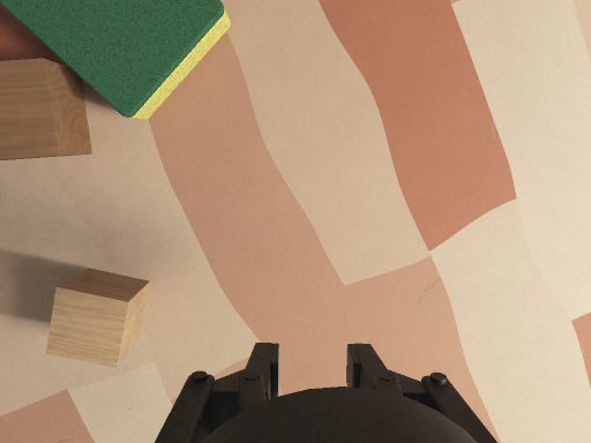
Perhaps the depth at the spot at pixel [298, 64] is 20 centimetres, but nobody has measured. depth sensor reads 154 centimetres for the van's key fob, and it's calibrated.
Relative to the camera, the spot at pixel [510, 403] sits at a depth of 28.1 centimetres.
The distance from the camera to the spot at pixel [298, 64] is 24.4 centimetres.
